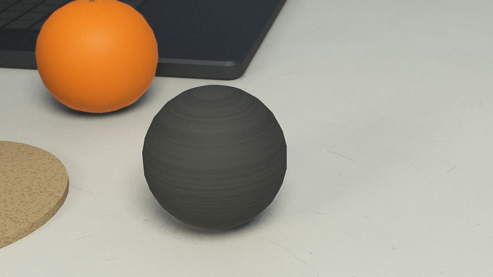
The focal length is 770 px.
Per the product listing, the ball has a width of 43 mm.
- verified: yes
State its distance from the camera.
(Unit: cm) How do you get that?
Actual span = 4.3 cm (as stated)
Endpoints: (142, 157), (286, 157)
Span in pixels = 286 - 142 = 144 px
Distance from the camera = focal length * actual span / span in pixels = 770 * 4.3 / 144 = 23.0 cm
